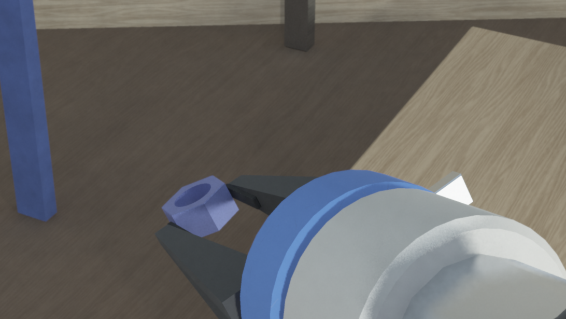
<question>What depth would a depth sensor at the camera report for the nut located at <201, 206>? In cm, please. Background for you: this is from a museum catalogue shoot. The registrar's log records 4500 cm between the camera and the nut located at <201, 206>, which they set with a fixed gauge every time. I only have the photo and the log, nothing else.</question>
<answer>I think there's been a mix-up: it looks like 49.4 cm, not 4500 cm.</answer>
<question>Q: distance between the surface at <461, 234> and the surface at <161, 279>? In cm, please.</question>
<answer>164.3 cm</answer>
